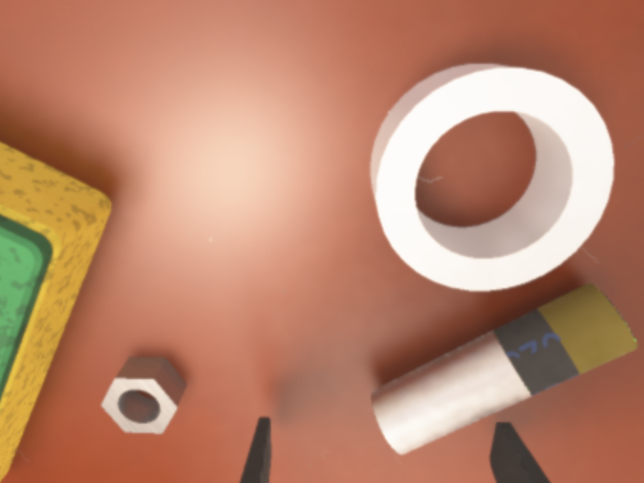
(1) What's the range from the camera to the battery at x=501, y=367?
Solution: 120 millimeters
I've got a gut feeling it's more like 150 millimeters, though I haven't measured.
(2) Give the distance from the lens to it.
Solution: 120 millimeters
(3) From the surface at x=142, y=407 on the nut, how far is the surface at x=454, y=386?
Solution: 91 millimeters
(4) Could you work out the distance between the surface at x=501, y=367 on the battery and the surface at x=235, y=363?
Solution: 73 millimeters
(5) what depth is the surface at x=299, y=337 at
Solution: 138 millimeters
